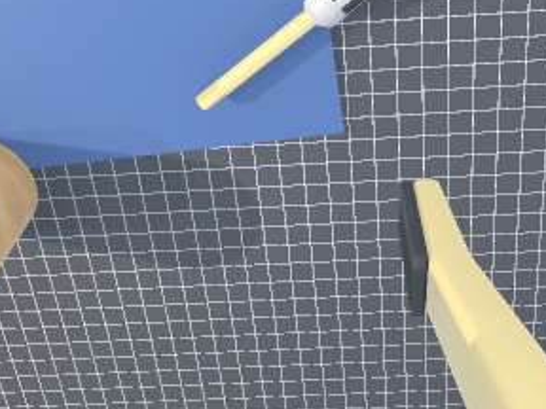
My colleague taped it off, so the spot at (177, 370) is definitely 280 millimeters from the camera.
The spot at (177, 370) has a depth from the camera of 280 millimeters.
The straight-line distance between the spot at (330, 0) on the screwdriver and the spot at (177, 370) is 148 millimeters.
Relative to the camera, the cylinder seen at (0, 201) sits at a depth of 220 millimeters.
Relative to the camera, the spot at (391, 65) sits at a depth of 214 millimeters.
